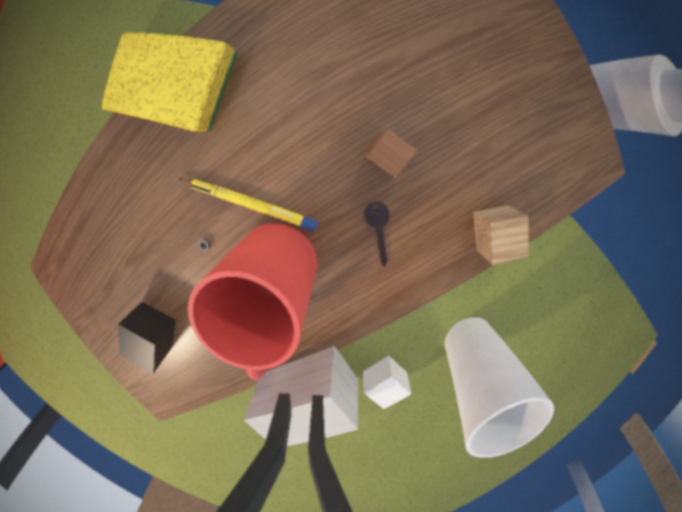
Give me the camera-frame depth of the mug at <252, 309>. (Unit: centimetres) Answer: Approx. 22.1 centimeters
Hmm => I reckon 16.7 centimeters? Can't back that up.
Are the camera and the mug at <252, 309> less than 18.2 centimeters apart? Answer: No
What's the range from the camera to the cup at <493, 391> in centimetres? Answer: Approx. 16.7 centimeters
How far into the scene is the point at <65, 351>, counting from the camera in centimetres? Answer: Approx. 31.4 centimeters
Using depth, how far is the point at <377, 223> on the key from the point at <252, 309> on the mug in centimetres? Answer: Approx. 11.8 centimeters
